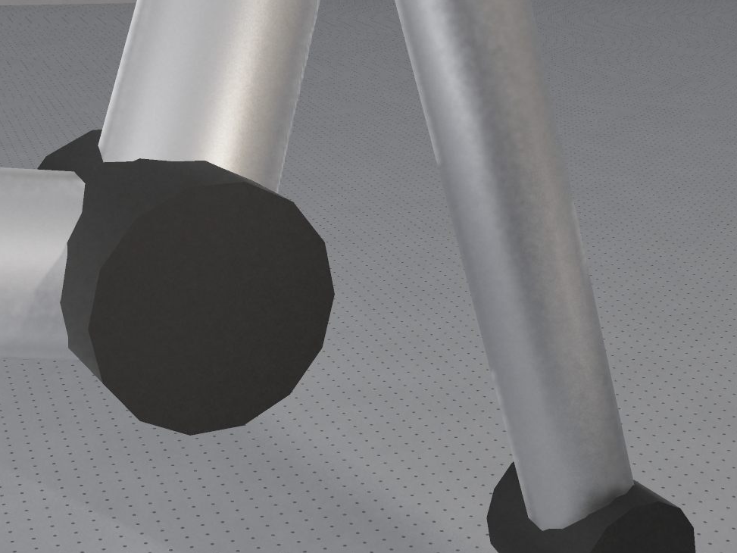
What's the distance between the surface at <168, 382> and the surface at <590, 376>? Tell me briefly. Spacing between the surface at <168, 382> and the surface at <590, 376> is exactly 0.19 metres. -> I get 0.19 metres.
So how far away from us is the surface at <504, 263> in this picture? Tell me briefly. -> 0.377 metres from the camera.
